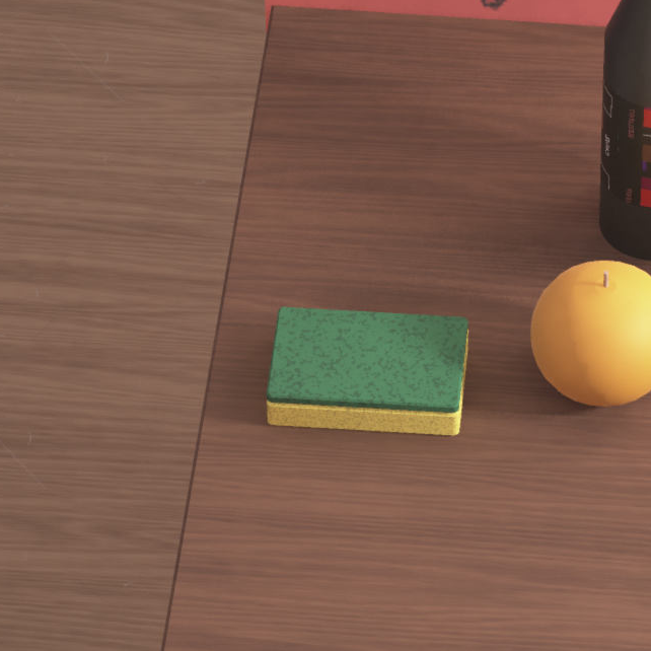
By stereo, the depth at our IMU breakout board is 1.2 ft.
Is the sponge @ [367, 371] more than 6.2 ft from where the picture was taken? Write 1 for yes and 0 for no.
1

